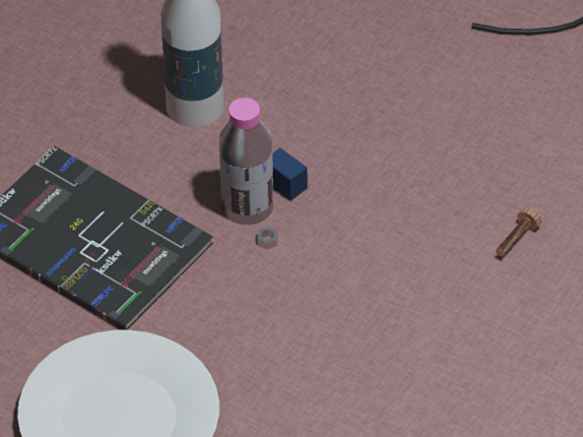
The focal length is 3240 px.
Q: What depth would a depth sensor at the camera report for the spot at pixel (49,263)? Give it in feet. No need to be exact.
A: About 11 ft
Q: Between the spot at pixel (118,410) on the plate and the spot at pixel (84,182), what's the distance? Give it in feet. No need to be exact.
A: About 1 ft
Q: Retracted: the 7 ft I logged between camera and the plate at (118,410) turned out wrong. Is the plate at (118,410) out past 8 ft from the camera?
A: Yes
